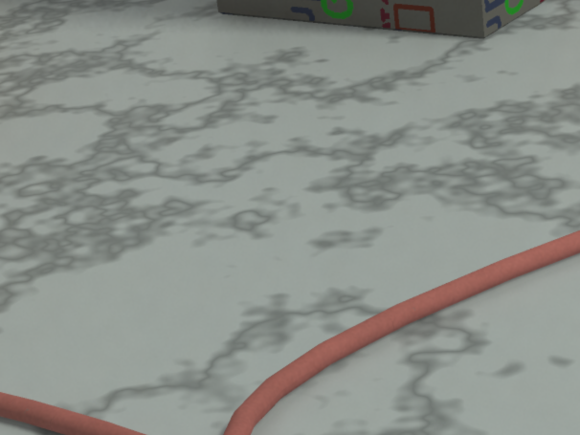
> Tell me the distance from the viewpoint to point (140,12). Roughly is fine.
57 centimeters
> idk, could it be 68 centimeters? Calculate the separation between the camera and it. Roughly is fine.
57 centimeters
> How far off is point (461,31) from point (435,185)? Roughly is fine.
11 centimeters
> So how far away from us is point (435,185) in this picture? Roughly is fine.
41 centimeters
